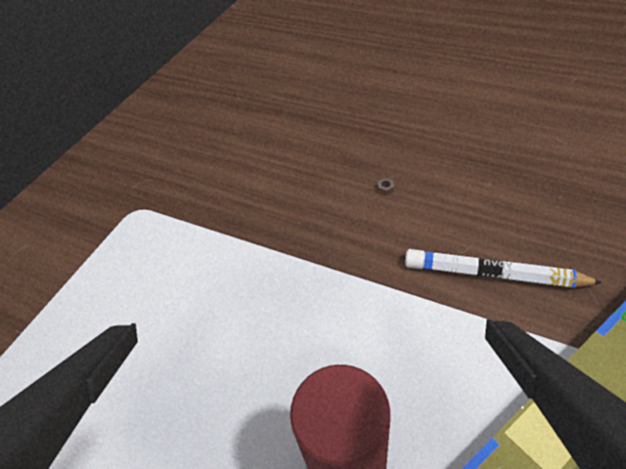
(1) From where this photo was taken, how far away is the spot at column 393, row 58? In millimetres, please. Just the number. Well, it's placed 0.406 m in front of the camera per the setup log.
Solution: 406
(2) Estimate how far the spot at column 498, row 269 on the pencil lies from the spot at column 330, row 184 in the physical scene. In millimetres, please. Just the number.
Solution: 119
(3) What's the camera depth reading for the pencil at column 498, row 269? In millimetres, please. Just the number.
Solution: 255
